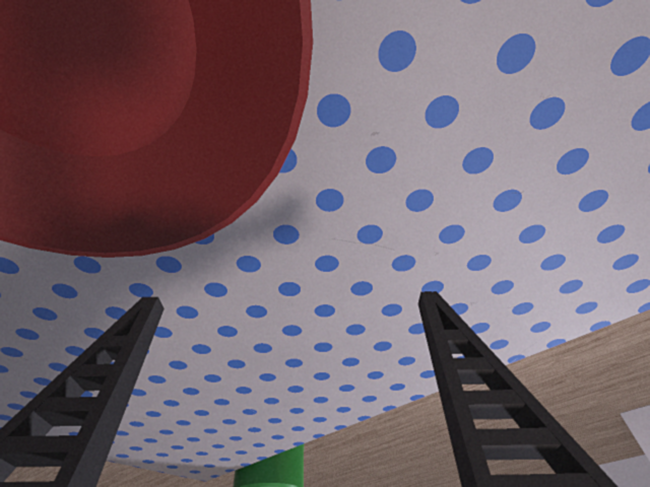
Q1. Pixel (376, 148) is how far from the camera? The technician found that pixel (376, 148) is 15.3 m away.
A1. Roughly 15.3 centimeters. The 15.3 m figure must have the wrong number or unit.

